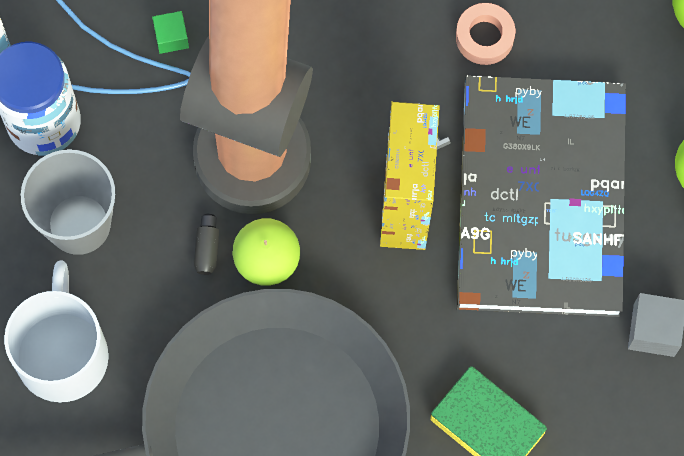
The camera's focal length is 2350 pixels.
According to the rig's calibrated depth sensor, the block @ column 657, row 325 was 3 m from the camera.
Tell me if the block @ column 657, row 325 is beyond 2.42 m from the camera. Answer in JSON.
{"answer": true}
